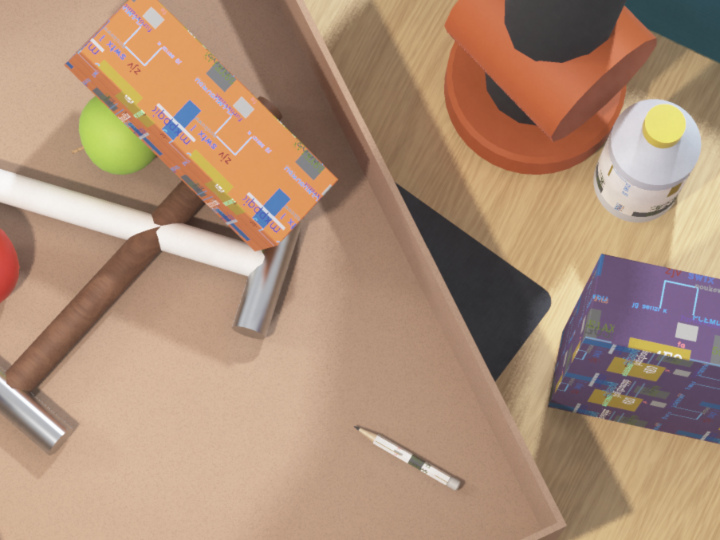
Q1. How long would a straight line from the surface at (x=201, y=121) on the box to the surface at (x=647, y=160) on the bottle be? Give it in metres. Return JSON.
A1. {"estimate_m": 0.33}

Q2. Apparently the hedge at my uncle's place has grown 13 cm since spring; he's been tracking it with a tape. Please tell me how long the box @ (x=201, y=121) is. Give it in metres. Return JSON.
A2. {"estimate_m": 0.2}

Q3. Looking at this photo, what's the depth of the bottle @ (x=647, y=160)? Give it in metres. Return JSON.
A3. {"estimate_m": 1.7}

